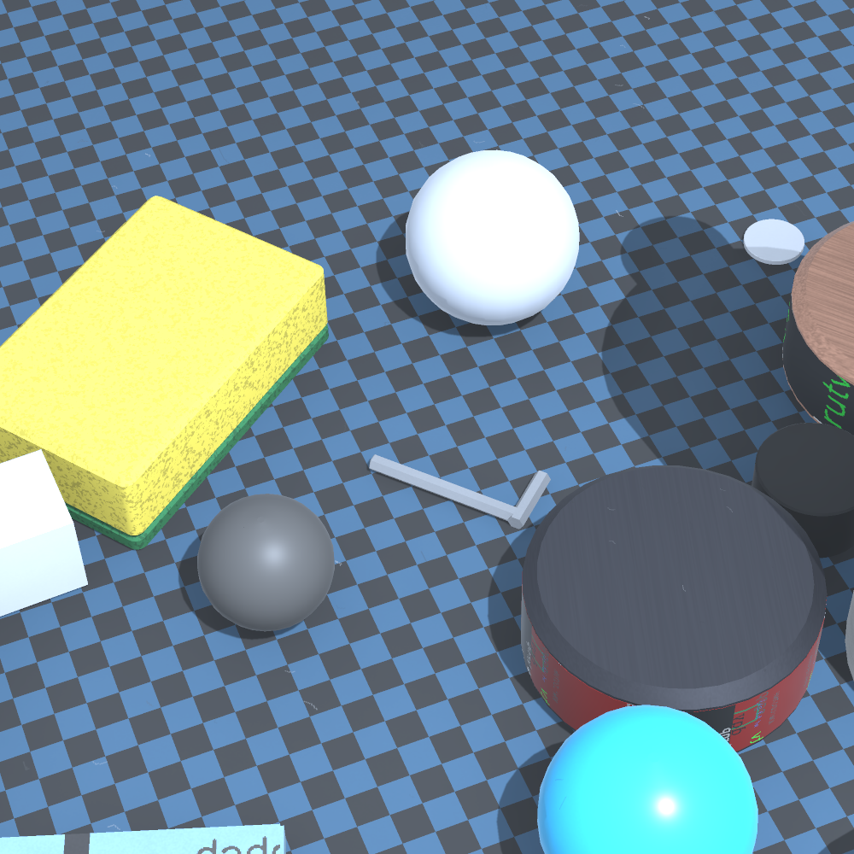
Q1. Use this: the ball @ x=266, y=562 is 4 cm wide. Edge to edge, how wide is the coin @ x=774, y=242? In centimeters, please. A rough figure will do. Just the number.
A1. 2

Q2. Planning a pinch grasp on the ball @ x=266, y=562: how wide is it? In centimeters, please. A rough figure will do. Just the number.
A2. 4

